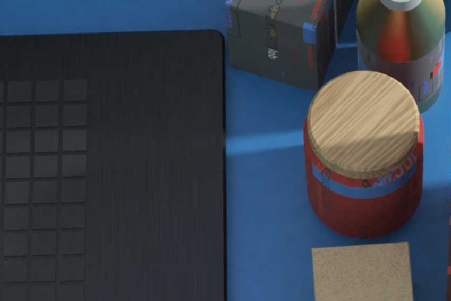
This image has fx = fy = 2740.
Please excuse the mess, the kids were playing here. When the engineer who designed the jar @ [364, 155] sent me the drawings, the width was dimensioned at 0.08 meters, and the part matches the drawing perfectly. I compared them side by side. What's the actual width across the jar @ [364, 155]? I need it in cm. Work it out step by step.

Physical size ≈ 8.0 cm (your figure)
Answer: 8.0 cm
